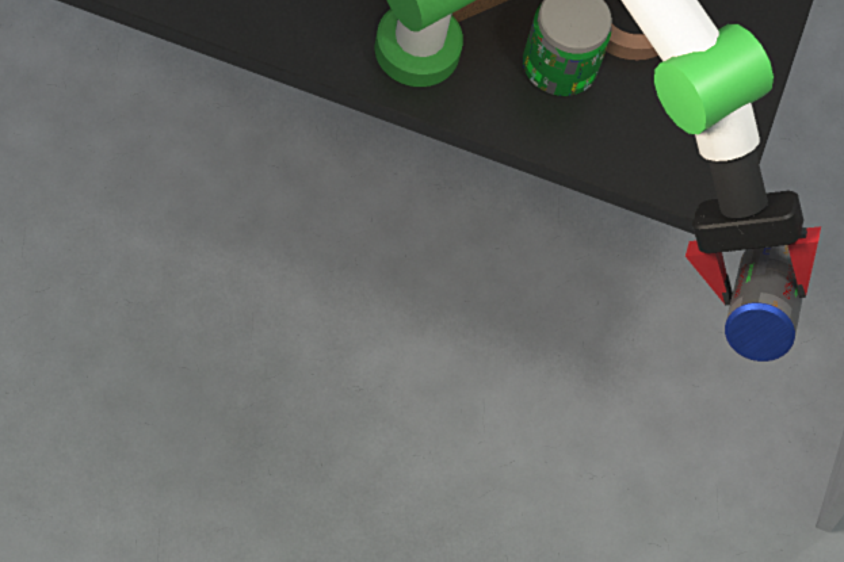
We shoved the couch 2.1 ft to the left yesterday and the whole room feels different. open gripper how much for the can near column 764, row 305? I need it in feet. 0.2
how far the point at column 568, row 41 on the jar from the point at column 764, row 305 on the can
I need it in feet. 1.6
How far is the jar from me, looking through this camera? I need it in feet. 8.8
